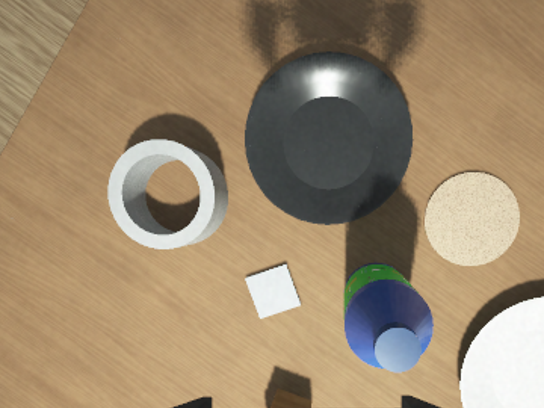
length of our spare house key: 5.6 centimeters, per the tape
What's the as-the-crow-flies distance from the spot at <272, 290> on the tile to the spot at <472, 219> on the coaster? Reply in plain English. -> roughly 22.1 centimeters
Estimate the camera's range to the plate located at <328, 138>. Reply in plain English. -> Roughly 43.4 centimeters from the viewpoint.
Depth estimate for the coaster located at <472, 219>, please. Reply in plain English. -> It's about 40.8 centimeters away.
